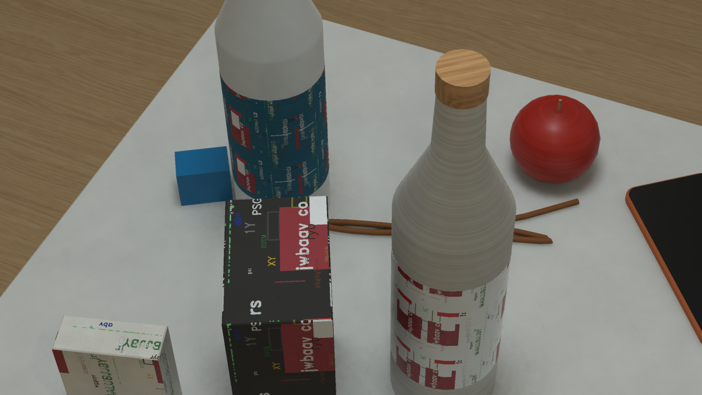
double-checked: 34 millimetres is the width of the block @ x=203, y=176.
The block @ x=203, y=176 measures 34 millimetres across.
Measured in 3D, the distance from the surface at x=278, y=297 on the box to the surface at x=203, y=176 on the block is 209 millimetres.
